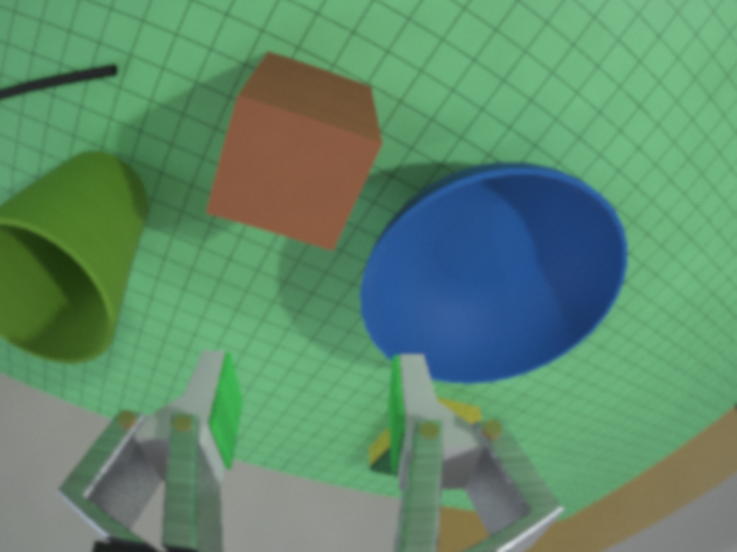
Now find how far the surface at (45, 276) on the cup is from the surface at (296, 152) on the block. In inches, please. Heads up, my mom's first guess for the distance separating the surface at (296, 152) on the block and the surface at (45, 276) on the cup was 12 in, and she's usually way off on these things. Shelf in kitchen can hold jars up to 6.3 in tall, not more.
6.5 in
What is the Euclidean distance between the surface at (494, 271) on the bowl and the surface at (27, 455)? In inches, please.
28.8 in
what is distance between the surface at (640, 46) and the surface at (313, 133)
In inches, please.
6.9 in
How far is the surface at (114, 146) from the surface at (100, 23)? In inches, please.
2.6 in
